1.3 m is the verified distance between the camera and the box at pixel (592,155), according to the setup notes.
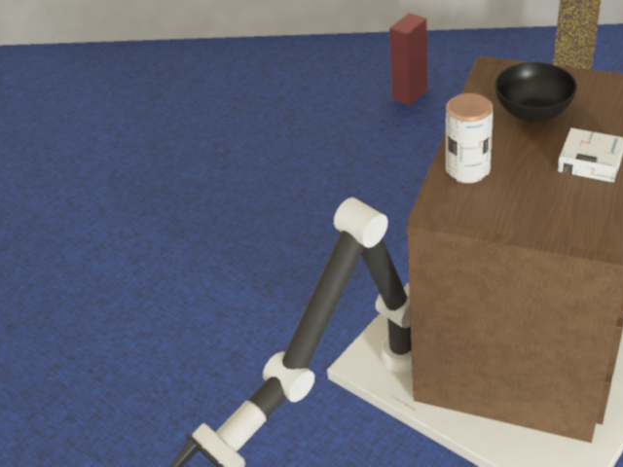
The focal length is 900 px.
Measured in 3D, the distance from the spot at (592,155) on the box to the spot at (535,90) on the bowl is 0.2 m.
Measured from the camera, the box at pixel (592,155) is 1.3 m away.
